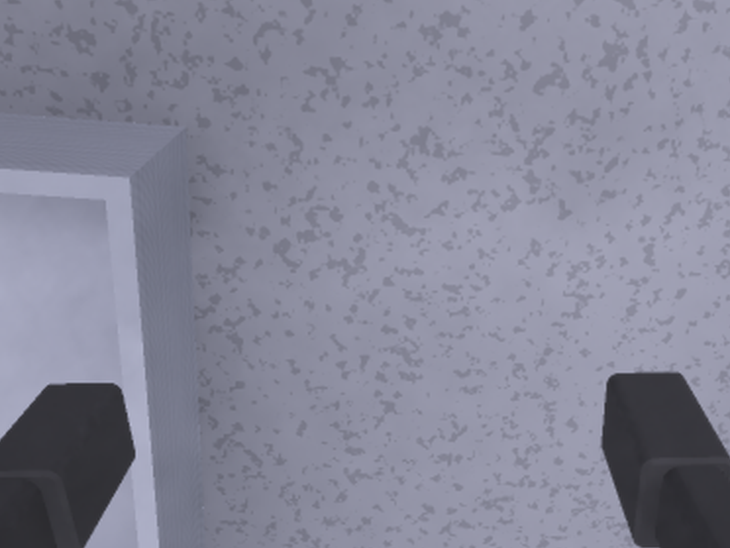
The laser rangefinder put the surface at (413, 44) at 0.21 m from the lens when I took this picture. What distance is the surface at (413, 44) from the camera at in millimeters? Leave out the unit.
210
